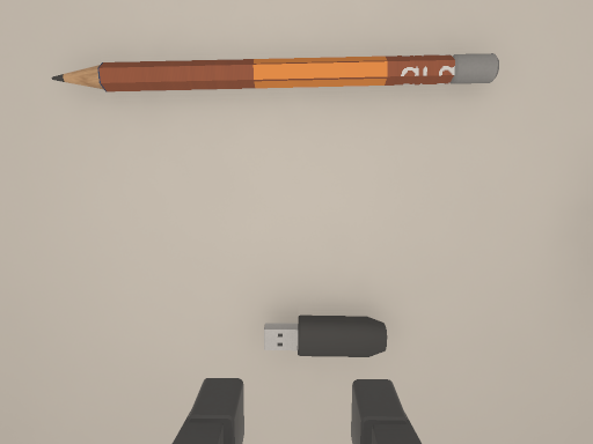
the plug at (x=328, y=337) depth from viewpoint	141 mm.
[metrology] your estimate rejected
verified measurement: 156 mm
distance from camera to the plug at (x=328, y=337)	156 mm.
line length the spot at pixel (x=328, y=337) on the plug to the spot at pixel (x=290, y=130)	79 mm.
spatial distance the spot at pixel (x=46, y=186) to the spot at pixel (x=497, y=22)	176 mm.
